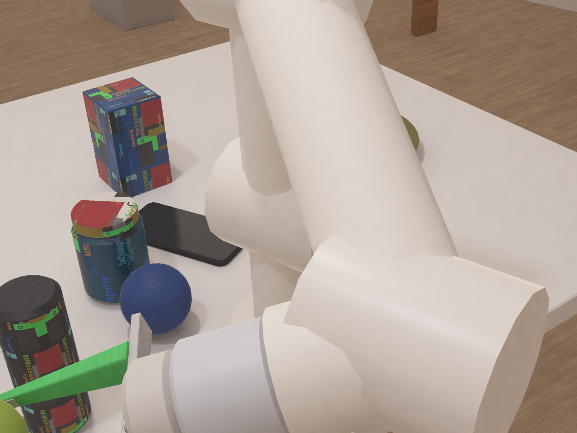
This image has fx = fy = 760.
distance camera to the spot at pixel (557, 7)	3865 millimetres
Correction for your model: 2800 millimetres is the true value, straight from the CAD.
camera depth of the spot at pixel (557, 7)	2800 millimetres
